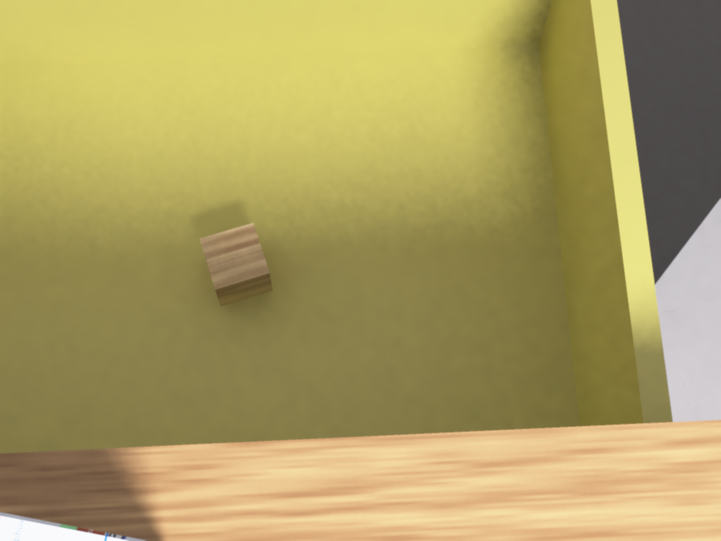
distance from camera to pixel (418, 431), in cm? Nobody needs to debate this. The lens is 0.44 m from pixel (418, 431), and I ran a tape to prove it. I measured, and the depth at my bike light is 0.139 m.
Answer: 44 centimetres.
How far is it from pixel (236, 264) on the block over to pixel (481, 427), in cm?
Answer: 10.5 centimetres.
